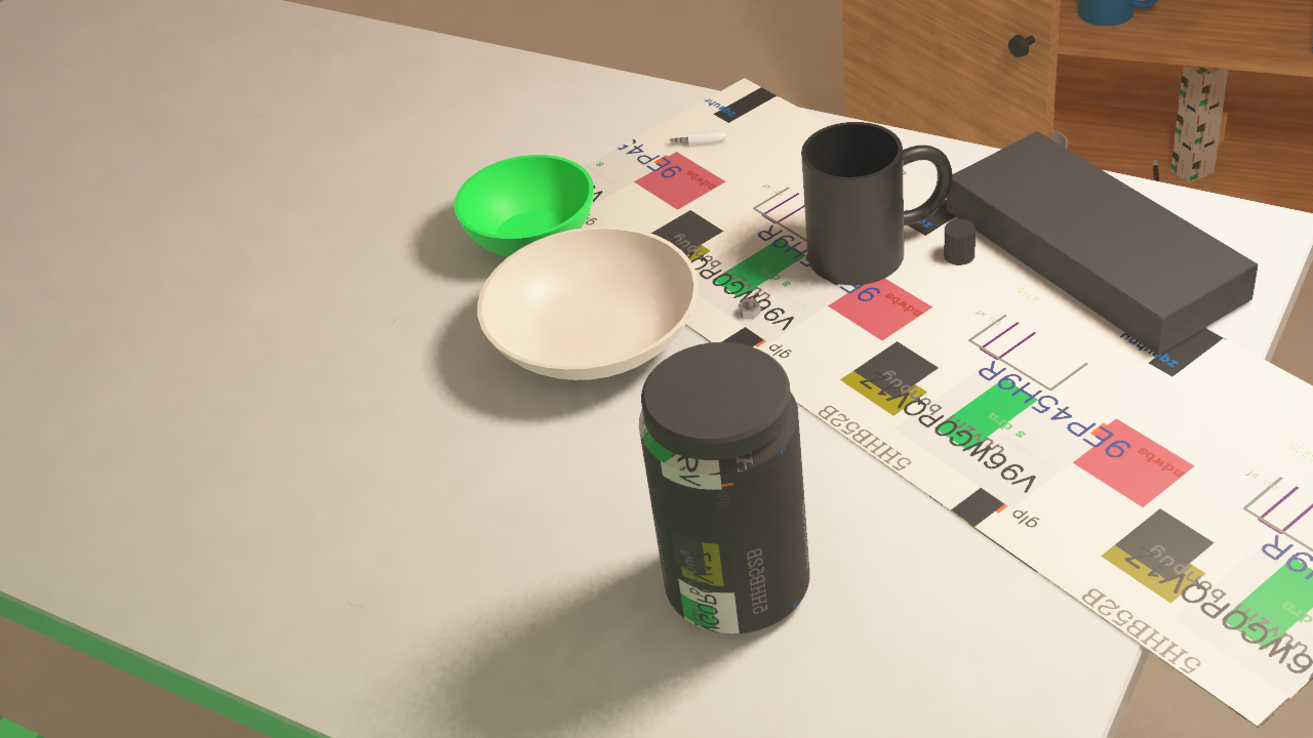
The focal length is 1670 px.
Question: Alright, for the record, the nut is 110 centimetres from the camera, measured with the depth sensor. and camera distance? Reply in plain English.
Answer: The distance from the camera to the nut is 110 centimetres.

